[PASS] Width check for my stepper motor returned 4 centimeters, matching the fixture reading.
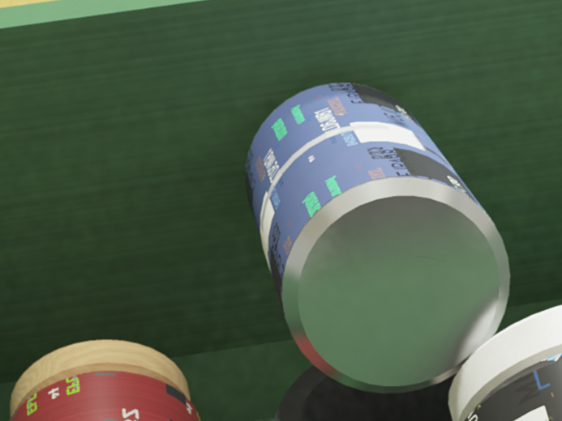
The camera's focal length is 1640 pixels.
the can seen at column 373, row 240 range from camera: 45.8 centimeters.
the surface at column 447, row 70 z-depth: 58.1 centimeters.
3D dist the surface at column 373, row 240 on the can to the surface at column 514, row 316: 21.5 centimeters.
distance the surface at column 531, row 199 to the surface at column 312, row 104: 12.2 centimeters.
